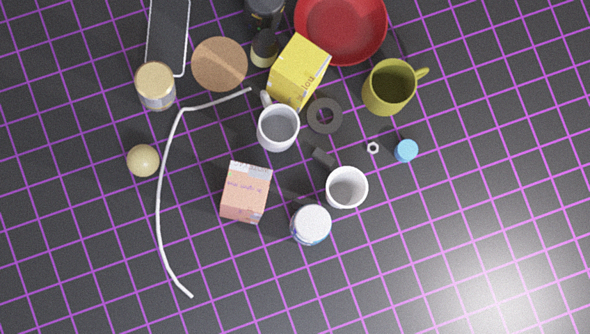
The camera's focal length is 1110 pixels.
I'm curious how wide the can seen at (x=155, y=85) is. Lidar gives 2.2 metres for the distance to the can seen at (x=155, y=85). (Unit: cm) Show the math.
Distance from the camera = 220.0 cm (as stated)
Edge pixels: (137, 90), (173, 81)
Size in pixels = sqrt((173 - 137)^2 + (90 - 81)^2) = 37 px
True size = distance from the camera * size in pixels / focal length = 220.0 * 37 / 1110 = 7.3 cm
